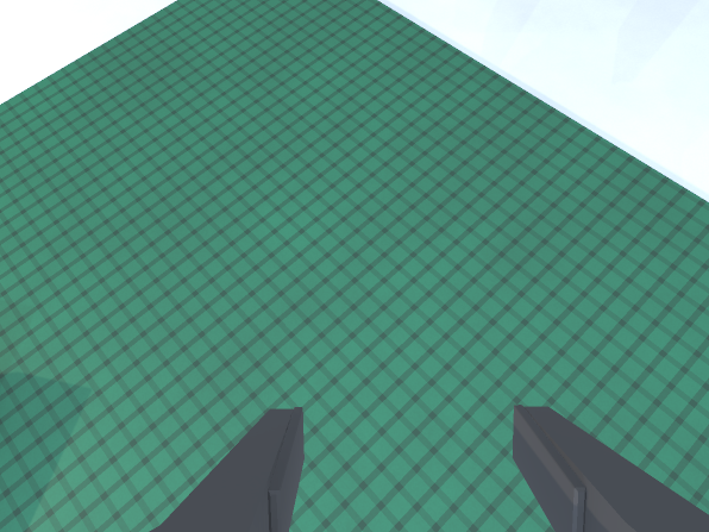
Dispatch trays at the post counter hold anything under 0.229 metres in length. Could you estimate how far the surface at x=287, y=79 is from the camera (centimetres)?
around 28.9 centimeters
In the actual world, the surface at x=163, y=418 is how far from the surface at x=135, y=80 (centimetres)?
around 19.3 centimeters
